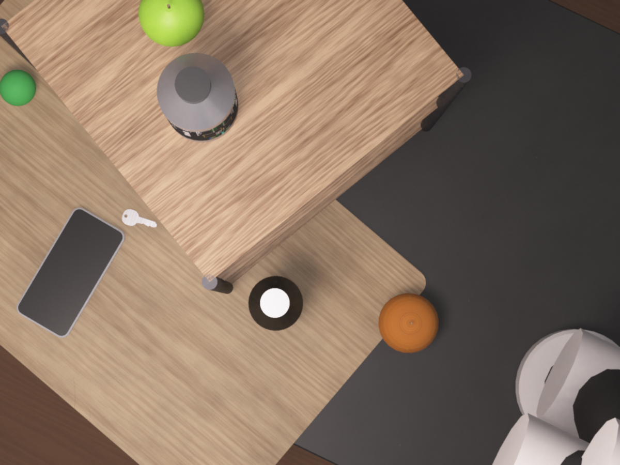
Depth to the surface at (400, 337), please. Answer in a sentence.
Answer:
It's about 1.72 m away.
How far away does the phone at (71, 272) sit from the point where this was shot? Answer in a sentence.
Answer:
The camera is 1.77 m from the phone at (71, 272).
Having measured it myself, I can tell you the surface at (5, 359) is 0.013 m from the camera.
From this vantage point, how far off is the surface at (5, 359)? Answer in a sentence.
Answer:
I think there's been a mix-up: it looks like 2.47 m, not 0.013 m.
